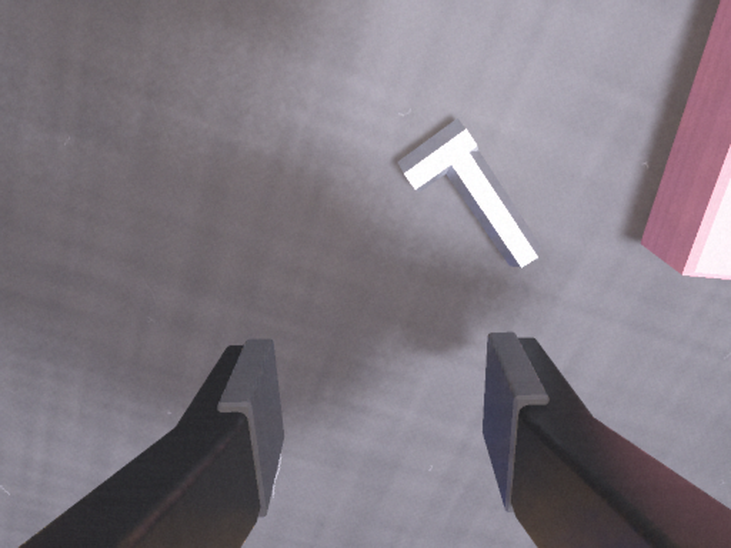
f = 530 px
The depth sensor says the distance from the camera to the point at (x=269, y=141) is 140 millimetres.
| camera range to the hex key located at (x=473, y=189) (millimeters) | 137 |
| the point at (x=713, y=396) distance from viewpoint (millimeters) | 175 |
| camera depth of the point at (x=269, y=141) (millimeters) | 140 |
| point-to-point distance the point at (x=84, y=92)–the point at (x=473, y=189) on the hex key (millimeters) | 101 |
